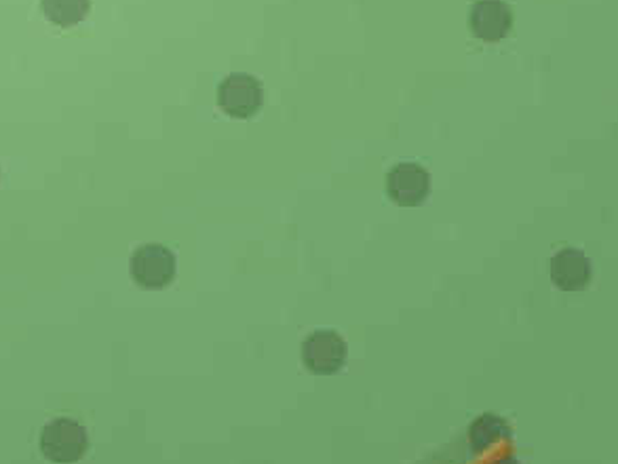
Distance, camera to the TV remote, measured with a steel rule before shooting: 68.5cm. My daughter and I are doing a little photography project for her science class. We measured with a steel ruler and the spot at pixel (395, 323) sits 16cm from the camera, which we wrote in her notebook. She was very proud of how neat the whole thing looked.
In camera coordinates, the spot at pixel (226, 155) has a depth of 16cm.
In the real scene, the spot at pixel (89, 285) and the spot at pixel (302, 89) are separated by 5.2cm, point to point.
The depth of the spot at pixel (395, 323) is 16cm.
